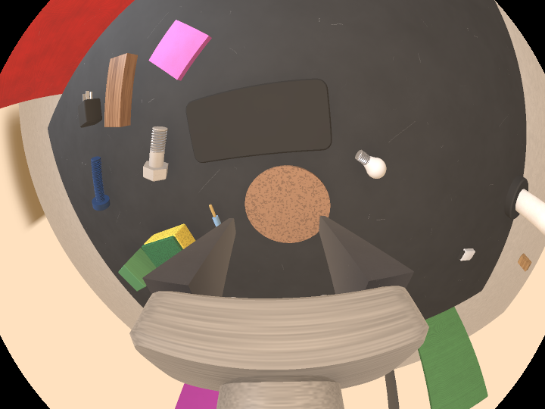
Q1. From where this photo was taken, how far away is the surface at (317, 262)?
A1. 25.4 cm

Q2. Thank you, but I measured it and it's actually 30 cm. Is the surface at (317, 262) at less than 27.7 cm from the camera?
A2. no

